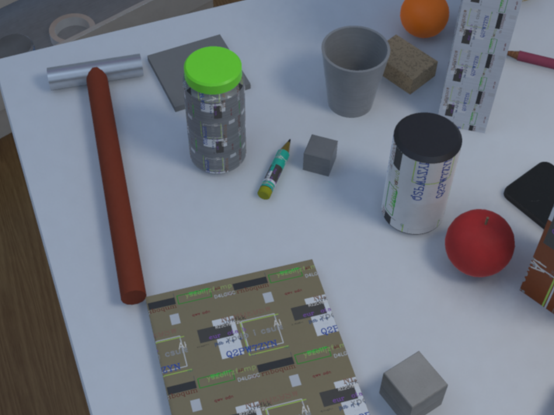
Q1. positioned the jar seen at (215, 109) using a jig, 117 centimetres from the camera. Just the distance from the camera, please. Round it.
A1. 117 centimetres

